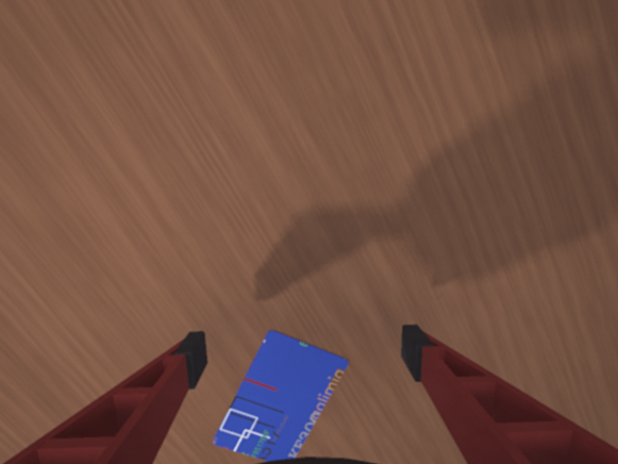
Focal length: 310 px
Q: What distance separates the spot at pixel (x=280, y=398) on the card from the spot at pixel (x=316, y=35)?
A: It comes to 20 cm.
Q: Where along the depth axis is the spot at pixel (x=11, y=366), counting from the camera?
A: 16.4 cm.
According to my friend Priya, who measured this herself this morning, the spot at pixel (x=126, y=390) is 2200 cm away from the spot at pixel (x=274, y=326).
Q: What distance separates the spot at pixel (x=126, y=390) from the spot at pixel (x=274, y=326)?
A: That 2200 cm doesn't fit this picture. I'd estimate 9.1 cm.
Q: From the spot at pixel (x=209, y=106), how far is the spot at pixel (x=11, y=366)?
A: I get 17.8 cm.
